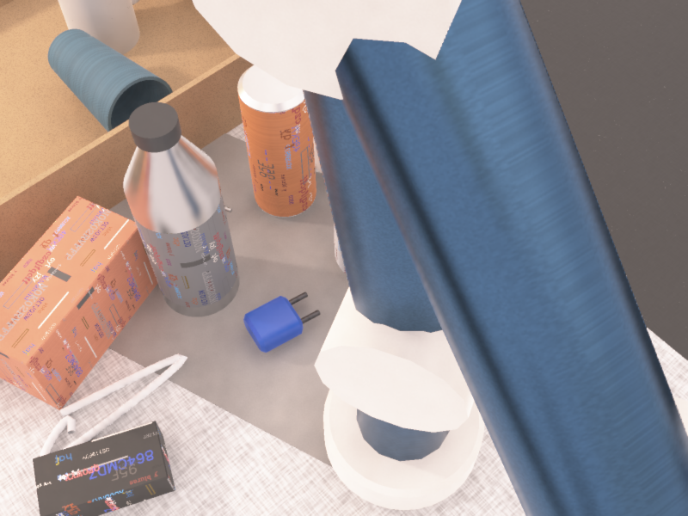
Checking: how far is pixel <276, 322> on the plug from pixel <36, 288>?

~17.1 cm.

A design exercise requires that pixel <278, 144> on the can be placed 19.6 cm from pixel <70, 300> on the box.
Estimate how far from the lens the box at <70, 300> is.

~55.9 cm.

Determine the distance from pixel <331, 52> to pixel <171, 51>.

~60 cm.

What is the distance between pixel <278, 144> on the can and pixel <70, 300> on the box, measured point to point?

~18.6 cm.

